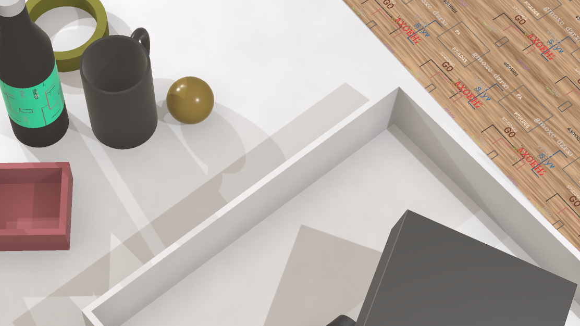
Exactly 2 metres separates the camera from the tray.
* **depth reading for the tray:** 2 metres
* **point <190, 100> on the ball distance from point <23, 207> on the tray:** 0.3 metres
